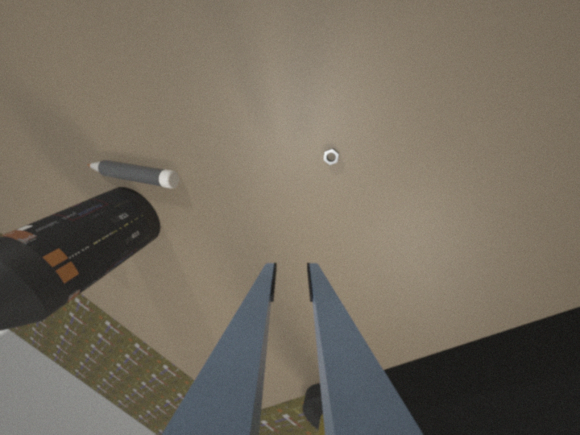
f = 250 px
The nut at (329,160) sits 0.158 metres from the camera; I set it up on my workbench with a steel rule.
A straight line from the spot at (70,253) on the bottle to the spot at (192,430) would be 0.17 metres long.
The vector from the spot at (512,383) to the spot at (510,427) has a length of 0.049 metres.
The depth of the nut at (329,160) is 0.158 metres.
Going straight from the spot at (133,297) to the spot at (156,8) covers 0.295 metres.
